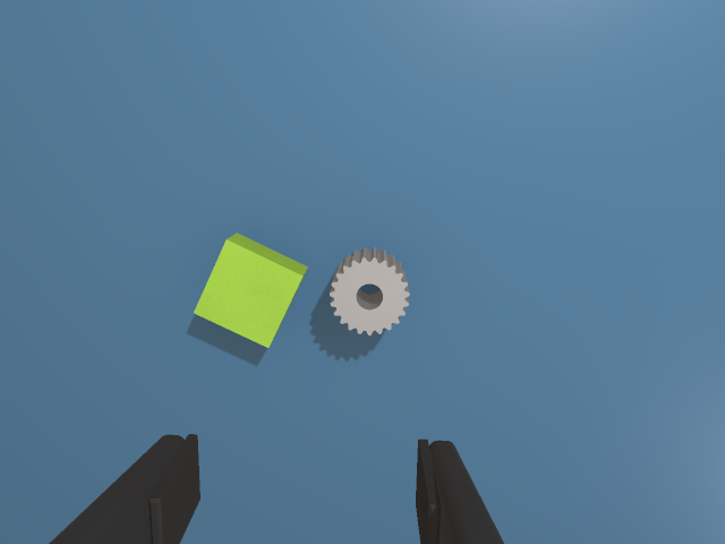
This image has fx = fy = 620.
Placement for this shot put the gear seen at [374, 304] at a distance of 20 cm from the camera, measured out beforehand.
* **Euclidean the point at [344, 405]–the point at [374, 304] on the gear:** 5 cm.
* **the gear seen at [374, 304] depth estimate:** 20 cm.
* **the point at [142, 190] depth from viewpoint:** 21 cm.
